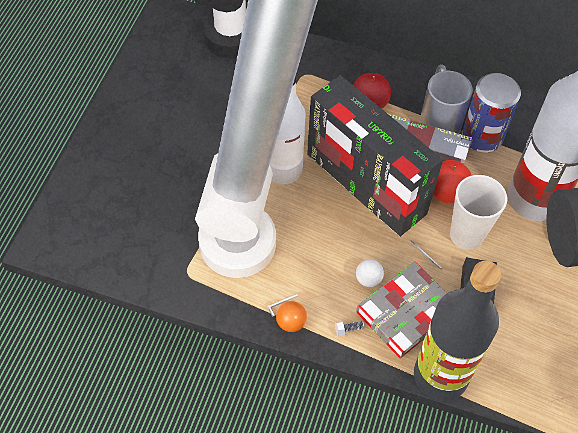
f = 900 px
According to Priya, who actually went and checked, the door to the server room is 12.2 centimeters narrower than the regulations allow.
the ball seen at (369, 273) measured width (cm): 3.9
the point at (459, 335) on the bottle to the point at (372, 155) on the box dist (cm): 31.6
